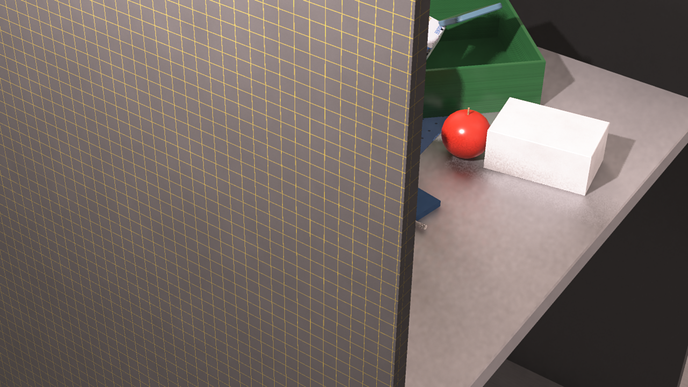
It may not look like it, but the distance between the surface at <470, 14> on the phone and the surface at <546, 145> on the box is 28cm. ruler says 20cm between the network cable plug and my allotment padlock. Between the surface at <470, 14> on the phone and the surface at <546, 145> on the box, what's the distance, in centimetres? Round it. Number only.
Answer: 28
